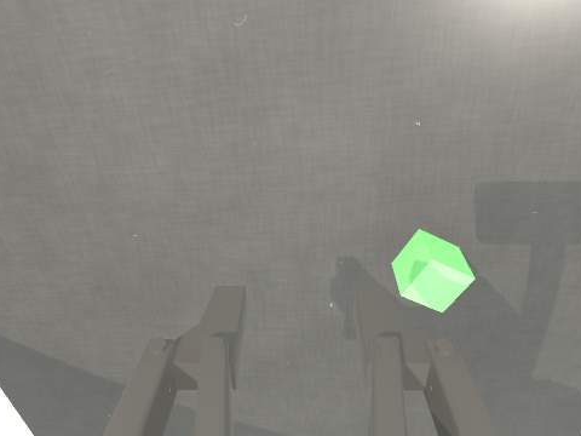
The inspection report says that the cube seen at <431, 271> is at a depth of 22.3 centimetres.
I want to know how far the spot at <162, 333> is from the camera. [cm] approximately 29.1 centimetres
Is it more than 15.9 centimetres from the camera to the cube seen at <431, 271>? yes
